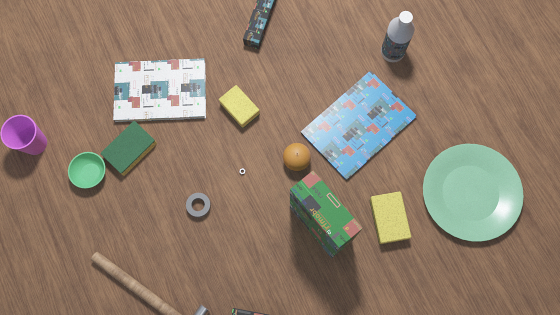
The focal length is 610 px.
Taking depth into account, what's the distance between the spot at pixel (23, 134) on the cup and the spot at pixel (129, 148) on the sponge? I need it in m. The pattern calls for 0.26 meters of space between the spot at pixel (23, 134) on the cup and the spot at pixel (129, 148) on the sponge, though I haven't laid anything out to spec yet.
0.27
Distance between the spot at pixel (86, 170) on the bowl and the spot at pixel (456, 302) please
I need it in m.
0.93
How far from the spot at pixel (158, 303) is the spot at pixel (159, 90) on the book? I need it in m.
0.52
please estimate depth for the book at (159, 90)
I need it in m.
1.52
